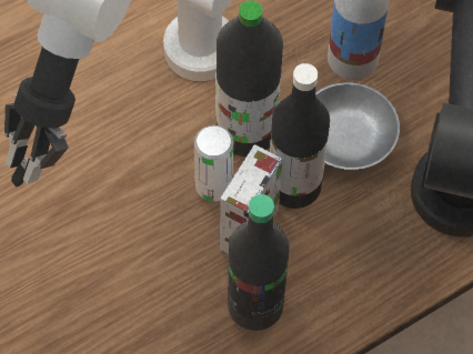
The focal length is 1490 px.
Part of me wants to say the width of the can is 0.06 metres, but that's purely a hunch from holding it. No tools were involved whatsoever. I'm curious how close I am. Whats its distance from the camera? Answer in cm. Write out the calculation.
Physical size ≈ 5.1 cm
Opposite edges: (194, 163), (232, 163)
Size in the image = 232 - 194 = 38 px
Depth = focal length × physical size / size in the image = 1490 × 5.1 / 38 = 200.0 cm
